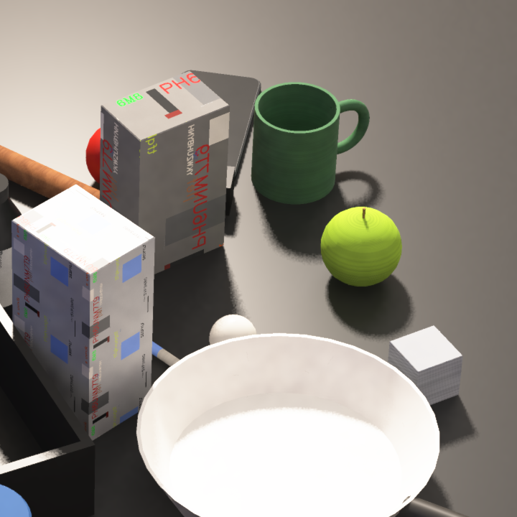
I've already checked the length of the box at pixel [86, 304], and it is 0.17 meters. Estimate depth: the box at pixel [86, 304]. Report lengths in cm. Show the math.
Real size = 17.0 cm (from the question)
Edges: (83, 189), (83, 426)
Size in the image = 426 - 189 = 237 px
Focal length ≈ 3220 px
Distance from the camera = focal length × real size / size in the image = 3220 × 17.0 / 237 = 231.0 cm
